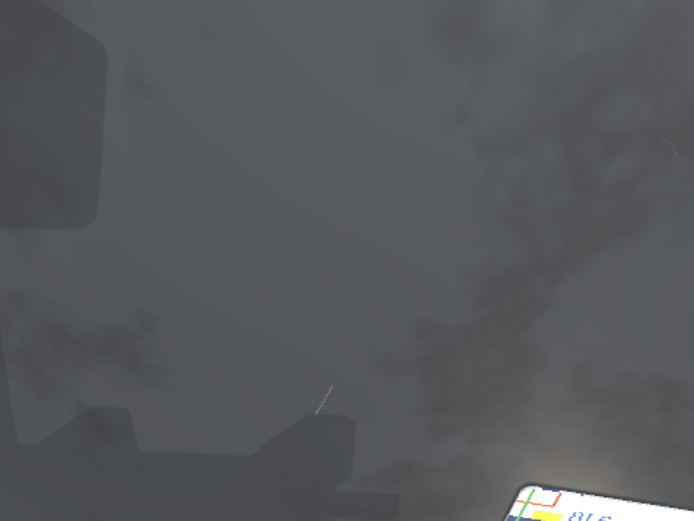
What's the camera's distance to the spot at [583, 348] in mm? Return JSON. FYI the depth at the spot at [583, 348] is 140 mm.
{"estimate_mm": 140}

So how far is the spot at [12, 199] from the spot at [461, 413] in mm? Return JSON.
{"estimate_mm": 117}

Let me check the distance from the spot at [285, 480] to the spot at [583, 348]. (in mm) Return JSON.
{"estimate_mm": 89}

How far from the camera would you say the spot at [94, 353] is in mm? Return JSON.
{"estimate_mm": 147}

